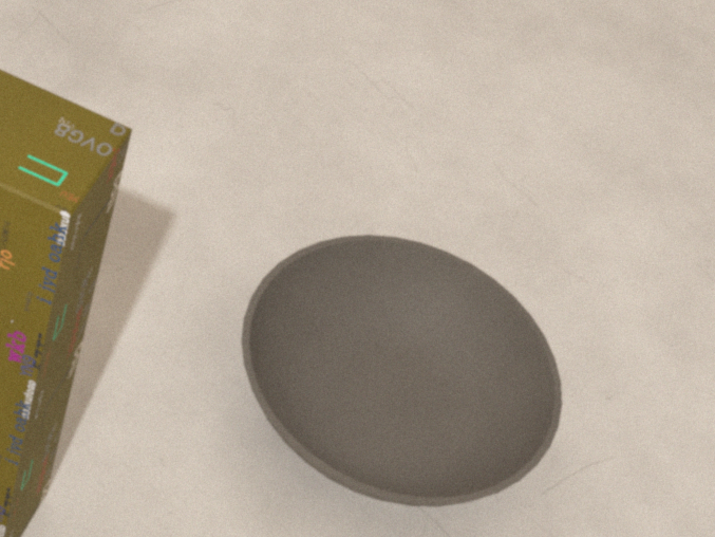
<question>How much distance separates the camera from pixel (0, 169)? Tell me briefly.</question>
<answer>Seen from the camera, pixel (0, 169) lies at a depth of 431 mm.</answer>
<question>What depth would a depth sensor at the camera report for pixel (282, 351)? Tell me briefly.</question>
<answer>Along the camera's viewing axis, pixel (282, 351) is 646 mm out.</answer>
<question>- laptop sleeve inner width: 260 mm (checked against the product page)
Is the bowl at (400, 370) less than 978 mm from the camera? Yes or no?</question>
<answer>yes</answer>
